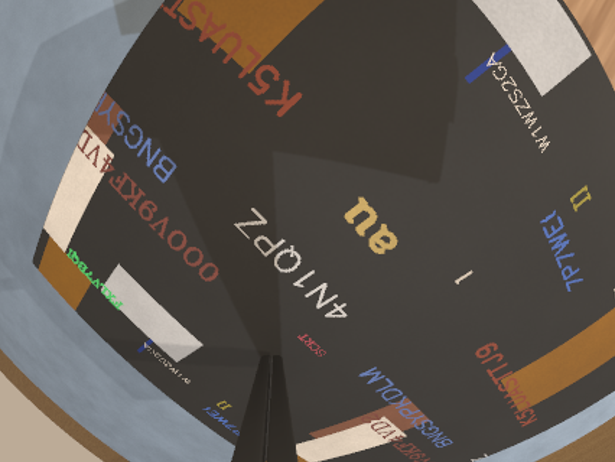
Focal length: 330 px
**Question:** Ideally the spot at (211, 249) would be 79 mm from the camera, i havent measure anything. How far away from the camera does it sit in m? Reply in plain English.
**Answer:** 0.081 m from the camera.

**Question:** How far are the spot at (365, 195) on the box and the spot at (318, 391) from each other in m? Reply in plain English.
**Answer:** Estimated: 0.065 m.

